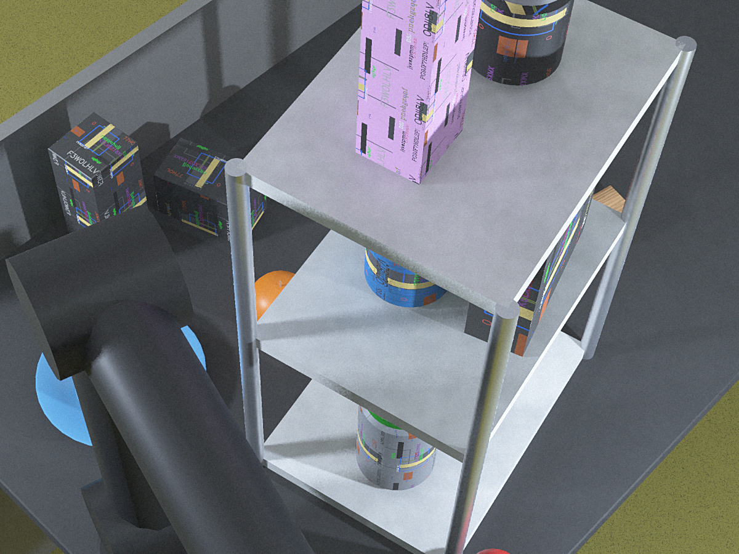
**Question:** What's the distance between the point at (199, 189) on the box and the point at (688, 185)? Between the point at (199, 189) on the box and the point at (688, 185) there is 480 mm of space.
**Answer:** 480 mm

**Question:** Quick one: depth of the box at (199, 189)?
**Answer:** 1242 mm

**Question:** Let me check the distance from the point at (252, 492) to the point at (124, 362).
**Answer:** 104 mm

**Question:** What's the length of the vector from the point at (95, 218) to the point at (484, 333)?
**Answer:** 388 mm

